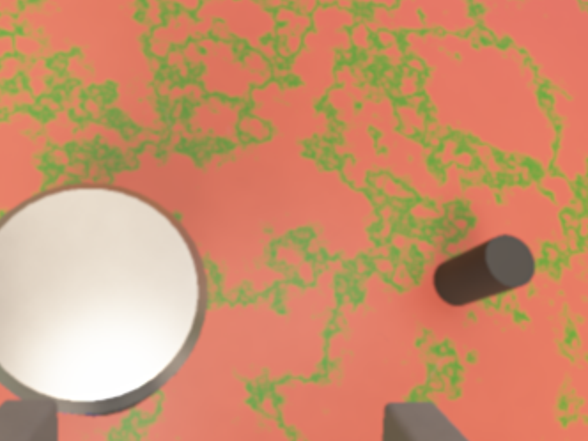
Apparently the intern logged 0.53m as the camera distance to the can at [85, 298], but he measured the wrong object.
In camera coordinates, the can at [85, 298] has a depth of 0.16m.
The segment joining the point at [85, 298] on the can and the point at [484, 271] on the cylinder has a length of 0.2m.
